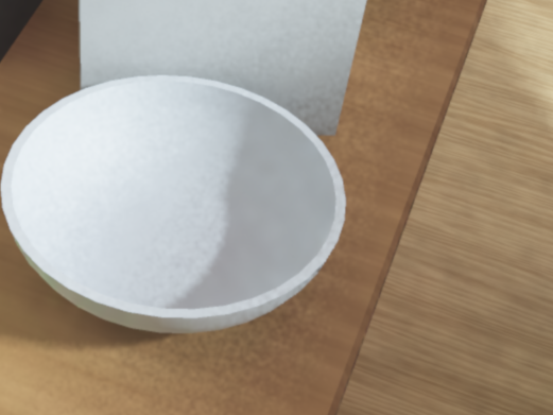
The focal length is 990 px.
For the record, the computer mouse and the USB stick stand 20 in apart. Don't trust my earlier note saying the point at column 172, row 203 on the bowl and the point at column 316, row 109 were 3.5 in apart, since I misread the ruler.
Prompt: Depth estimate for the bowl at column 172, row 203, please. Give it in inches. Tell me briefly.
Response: Estimated at 13.3 in.

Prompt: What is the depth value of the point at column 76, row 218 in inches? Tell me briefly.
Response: It's roughly 12.8 in from the lens.

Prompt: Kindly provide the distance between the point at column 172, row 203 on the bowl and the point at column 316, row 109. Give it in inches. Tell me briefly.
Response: approx 2.7 in

